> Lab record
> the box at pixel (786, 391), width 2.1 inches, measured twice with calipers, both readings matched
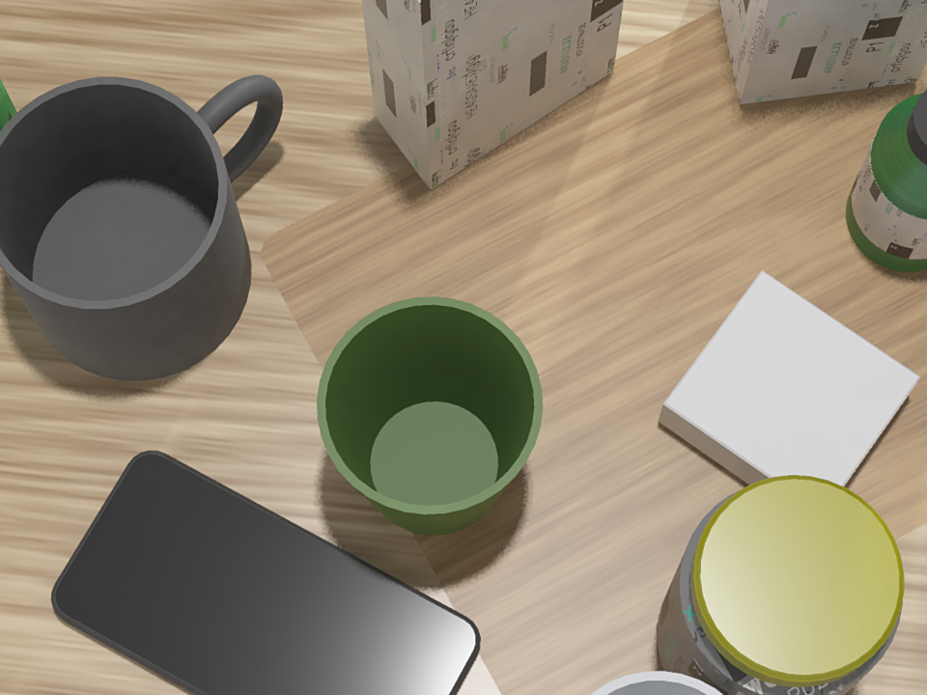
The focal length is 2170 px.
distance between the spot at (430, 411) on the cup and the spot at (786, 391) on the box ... 4 inches
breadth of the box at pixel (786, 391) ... 2.1 inches
